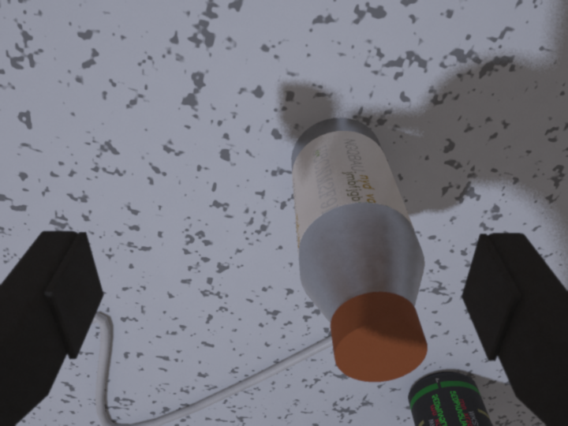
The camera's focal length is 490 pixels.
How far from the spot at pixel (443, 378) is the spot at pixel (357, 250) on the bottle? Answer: About 23.8 cm
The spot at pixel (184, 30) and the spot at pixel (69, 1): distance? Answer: About 4.9 cm
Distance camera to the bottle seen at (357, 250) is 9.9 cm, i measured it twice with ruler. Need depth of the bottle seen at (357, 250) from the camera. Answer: 9.9 cm
